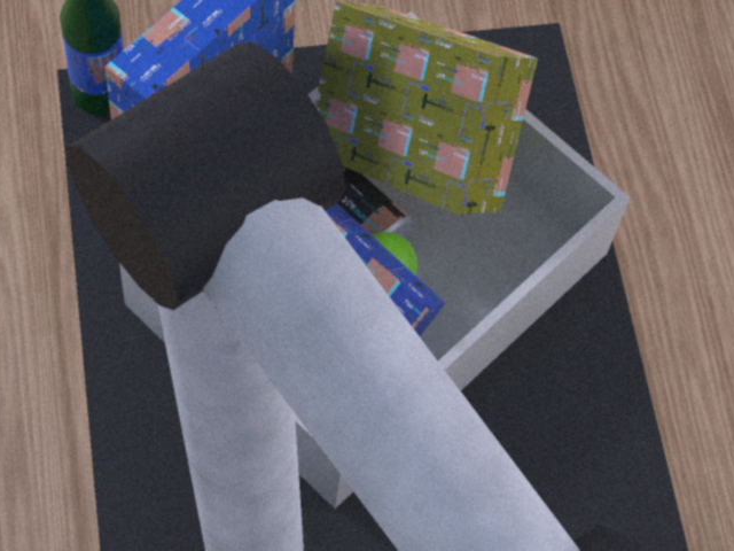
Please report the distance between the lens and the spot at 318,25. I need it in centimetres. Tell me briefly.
Maybe 293.6cm.
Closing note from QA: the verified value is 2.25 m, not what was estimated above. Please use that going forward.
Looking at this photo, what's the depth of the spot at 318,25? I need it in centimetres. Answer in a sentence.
That's 225cm.
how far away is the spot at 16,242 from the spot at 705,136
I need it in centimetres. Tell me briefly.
88.3cm
